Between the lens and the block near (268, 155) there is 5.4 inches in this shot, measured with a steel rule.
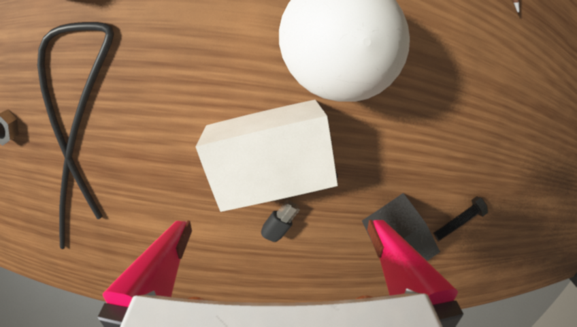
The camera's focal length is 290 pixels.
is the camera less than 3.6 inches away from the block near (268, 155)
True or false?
false

